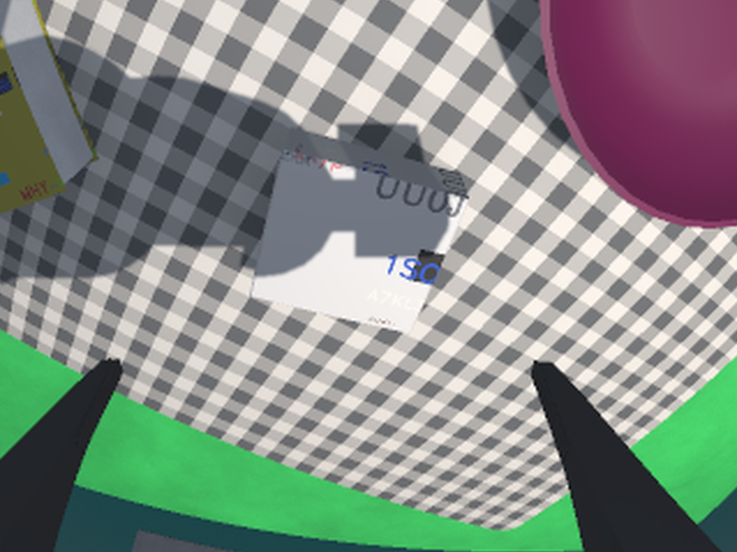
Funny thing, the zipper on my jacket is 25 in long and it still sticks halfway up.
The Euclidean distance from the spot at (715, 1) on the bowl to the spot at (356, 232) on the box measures 6.6 in.
